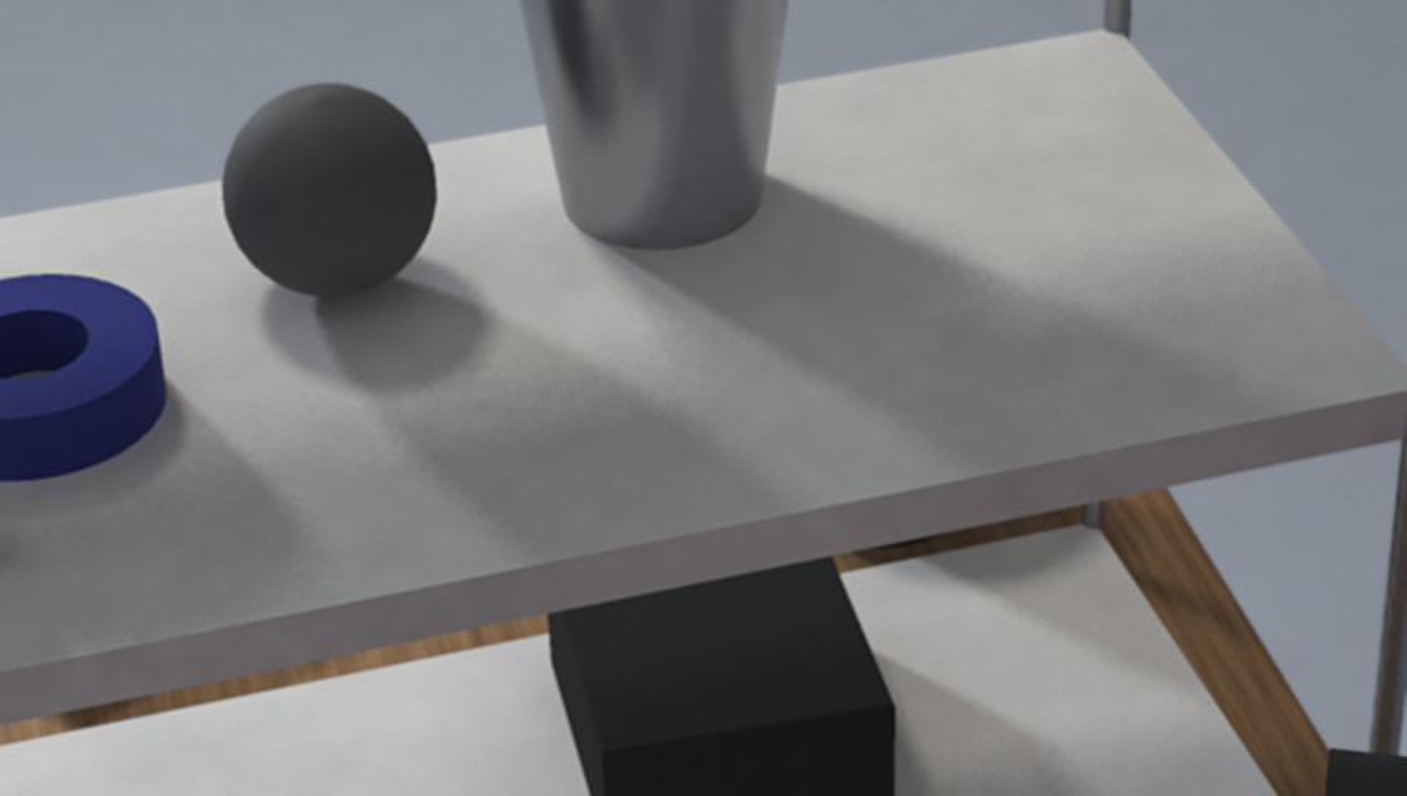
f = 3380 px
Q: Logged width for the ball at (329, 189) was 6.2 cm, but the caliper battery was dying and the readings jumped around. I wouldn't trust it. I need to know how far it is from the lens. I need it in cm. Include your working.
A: Actual size ≈ 5.5 cm
Opposite edges: (223, 190), (435, 190)
Size in the image = 435 - 223 = 212 px
Depth = focal length * actual size / size in the image = 3380 * 5.5 / 212 = 87.7 cm
